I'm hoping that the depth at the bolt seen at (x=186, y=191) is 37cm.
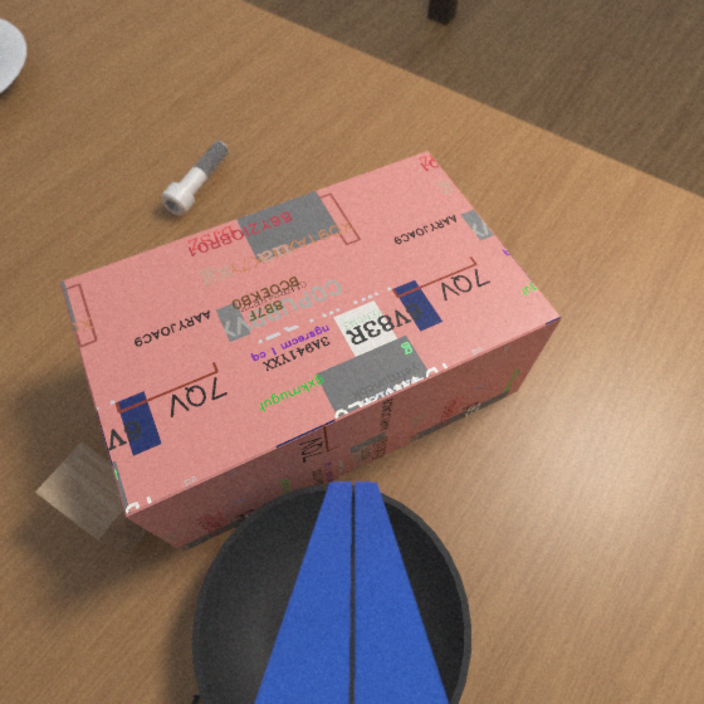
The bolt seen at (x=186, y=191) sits 36cm from the camera.
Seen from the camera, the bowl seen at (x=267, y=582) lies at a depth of 25cm.
